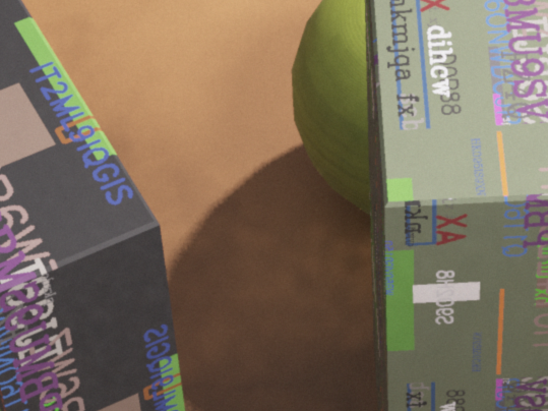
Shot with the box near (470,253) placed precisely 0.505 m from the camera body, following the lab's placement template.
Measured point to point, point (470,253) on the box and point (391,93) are 0.036 m apart.
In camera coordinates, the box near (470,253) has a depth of 0.505 m.
